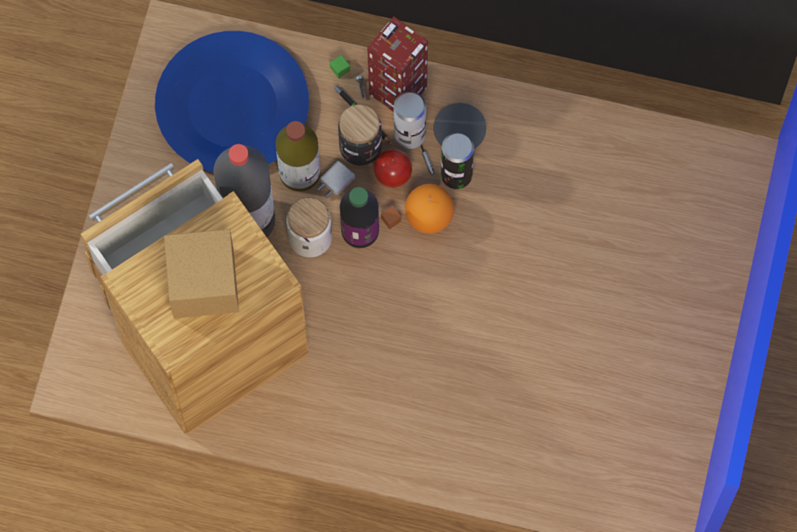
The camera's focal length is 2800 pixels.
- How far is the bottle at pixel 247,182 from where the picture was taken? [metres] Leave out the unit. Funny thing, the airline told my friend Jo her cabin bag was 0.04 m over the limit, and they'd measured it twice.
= 4.42
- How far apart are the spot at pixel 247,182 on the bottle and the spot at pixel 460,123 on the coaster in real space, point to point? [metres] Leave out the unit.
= 0.47
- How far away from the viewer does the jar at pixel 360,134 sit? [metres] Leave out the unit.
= 4.6
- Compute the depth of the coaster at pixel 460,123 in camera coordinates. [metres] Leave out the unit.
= 4.72
